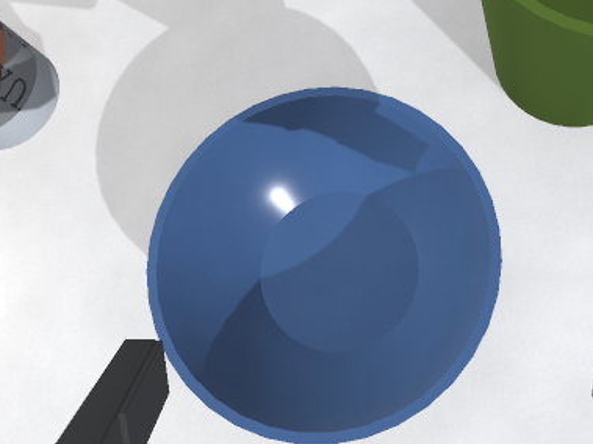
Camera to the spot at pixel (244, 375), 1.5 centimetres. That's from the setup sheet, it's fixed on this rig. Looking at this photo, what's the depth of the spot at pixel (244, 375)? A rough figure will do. That 1.5 centimetres doesn't fit this picture. I'd estimate 20 centimetres.
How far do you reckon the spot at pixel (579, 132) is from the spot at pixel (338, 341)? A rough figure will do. About 11 centimetres apart.
